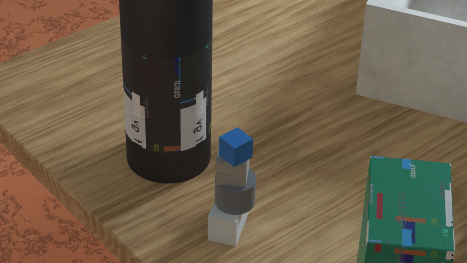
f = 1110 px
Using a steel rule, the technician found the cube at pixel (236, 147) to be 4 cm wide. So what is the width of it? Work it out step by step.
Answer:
Real span ≈ 4.0 cm (given)
Answer: 4.0 cm
